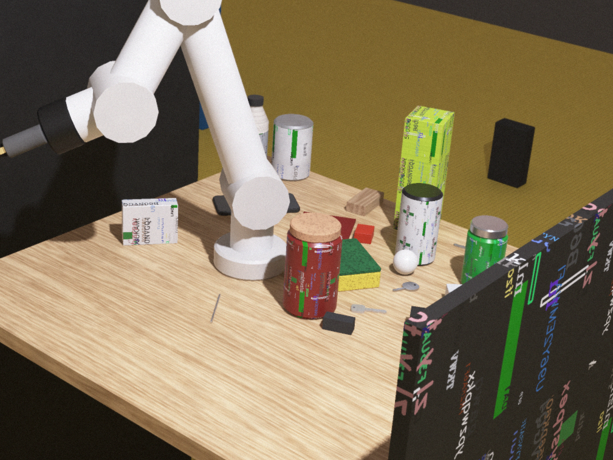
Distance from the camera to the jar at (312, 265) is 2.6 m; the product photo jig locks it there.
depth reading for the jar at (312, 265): 2.6 m.
